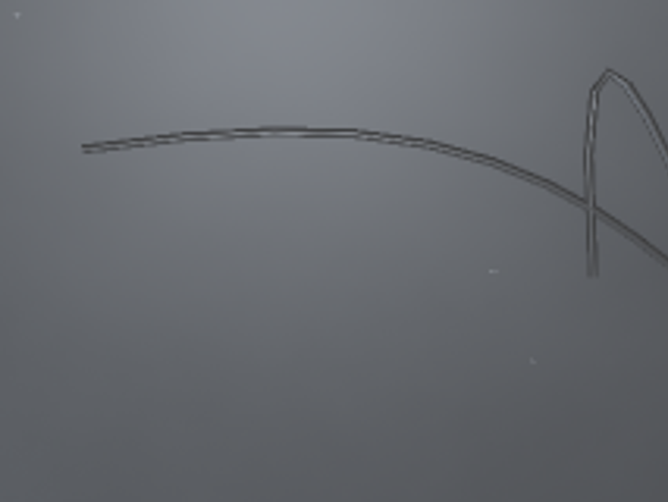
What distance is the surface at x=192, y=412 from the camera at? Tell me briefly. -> Close to 45.3 centimeters.
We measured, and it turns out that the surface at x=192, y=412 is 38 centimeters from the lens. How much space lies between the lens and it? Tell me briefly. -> The depth is 38 centimeters.
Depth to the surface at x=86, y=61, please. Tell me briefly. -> The camera is 35.7 centimeters from the surface at x=86, y=61.
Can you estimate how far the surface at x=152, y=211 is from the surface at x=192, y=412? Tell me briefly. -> I get 5.9 centimeters.
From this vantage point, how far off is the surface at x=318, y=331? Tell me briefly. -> The depth is 37.5 centimeters.
